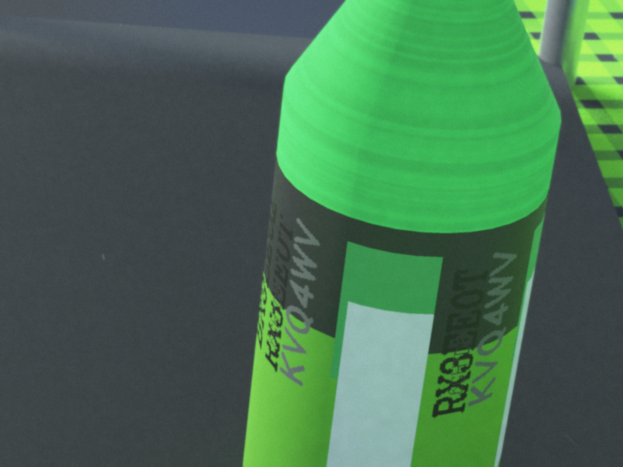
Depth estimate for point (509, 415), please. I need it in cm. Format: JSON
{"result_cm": 60.5}
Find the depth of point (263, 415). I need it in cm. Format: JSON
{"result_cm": 52}
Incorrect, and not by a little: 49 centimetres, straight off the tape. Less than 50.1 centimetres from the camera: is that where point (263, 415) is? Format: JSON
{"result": true}
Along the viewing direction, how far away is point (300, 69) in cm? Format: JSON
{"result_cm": 45.8}
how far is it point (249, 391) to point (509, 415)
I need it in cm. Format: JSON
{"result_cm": 7.2}
